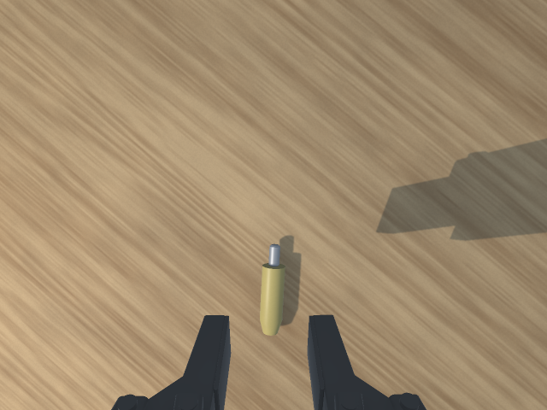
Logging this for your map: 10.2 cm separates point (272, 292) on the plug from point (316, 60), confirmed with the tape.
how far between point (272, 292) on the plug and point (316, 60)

10.2 cm

